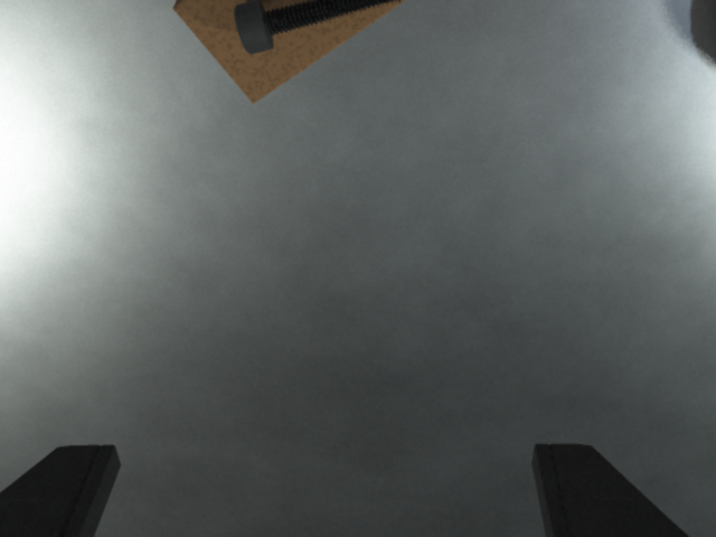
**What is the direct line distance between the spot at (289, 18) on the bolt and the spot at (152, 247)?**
About 169 mm.

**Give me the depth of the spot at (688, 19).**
About 304 mm.

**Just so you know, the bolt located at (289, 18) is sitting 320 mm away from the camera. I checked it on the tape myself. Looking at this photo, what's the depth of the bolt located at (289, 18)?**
320 mm.

